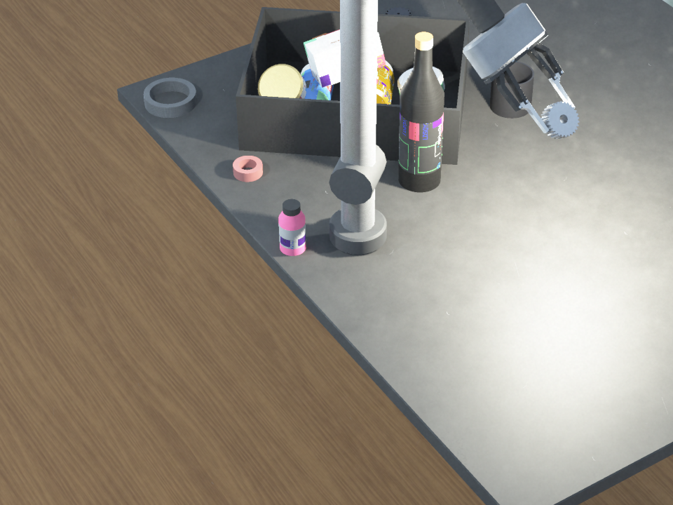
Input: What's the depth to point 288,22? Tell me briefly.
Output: The distance between the lens and point 288,22 is 10 feet.
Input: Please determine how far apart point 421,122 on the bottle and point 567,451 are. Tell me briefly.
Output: Measured in 3D, the distance from point 421,122 on the bottle to point 567,451 is 2.2 feet.
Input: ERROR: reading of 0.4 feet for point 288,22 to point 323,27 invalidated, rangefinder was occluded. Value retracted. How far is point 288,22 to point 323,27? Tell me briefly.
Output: As the crow flies, point 288,22 to point 323,27 is 0.2 feet.
